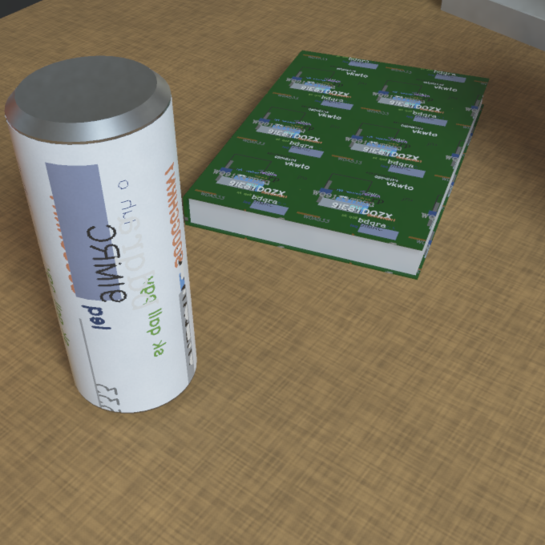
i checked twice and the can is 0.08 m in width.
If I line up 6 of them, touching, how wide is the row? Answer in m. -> 0.48 m.
